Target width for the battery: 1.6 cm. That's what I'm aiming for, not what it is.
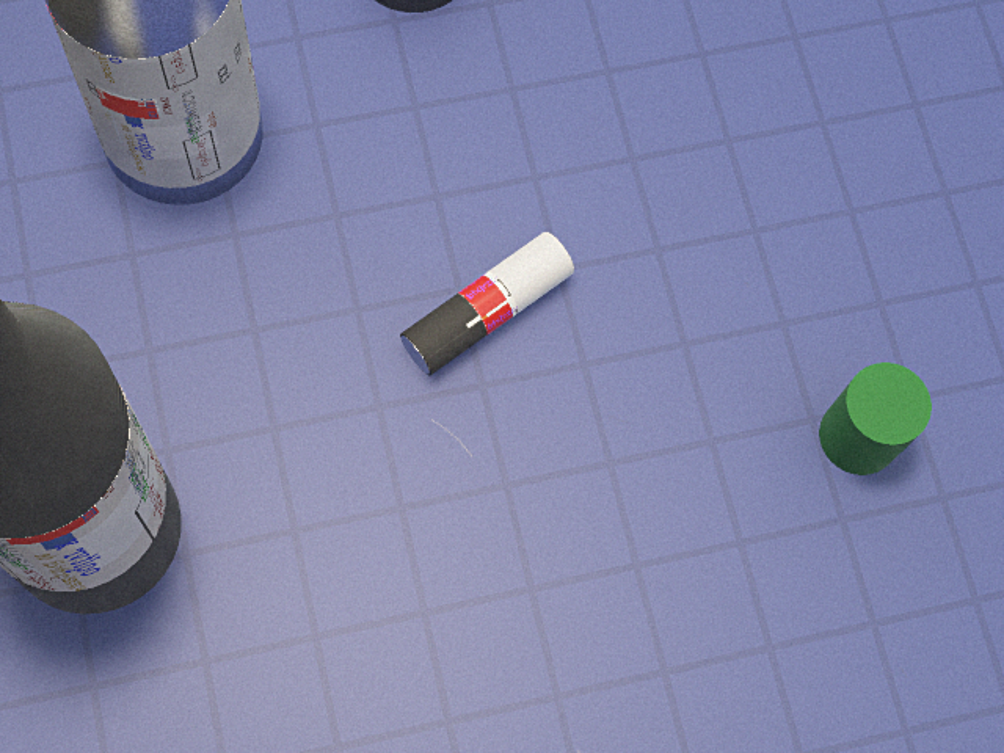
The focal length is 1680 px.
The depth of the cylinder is 56.2 cm.
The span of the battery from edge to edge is 1.8 cm.
